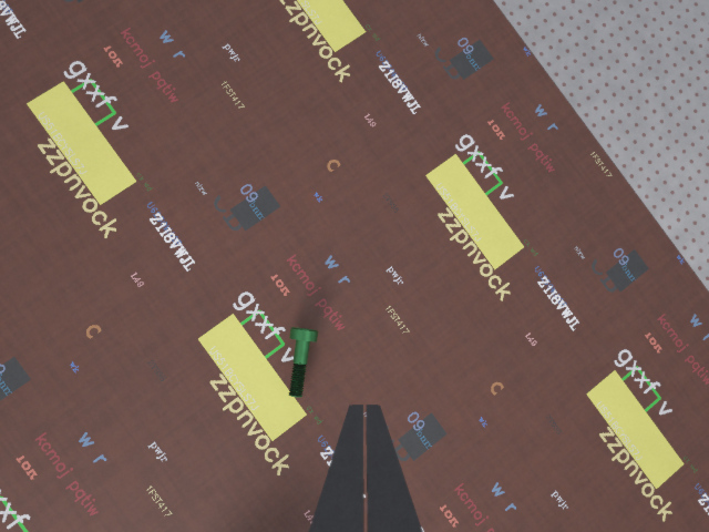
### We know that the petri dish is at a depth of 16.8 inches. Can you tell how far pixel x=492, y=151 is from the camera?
12.3 inches.

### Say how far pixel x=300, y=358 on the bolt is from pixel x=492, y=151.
6.6 inches.

